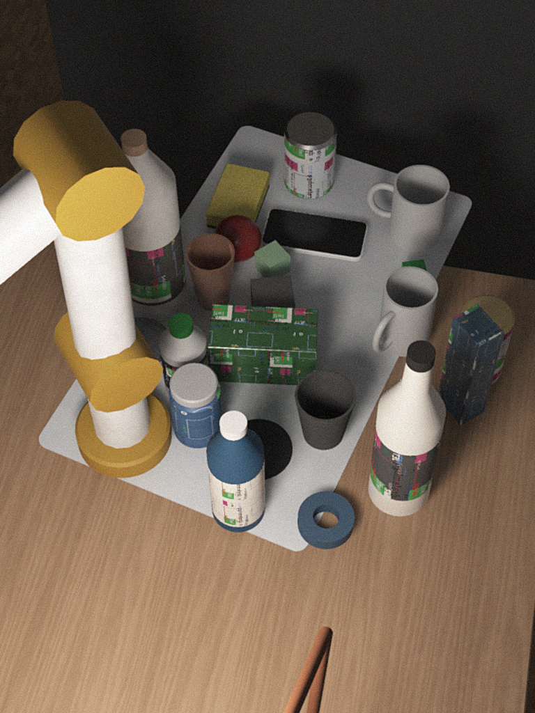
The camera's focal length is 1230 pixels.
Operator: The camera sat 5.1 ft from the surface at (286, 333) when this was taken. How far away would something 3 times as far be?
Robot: That would be 15.3 ft.
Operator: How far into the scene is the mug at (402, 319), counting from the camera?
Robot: 5.1 ft.
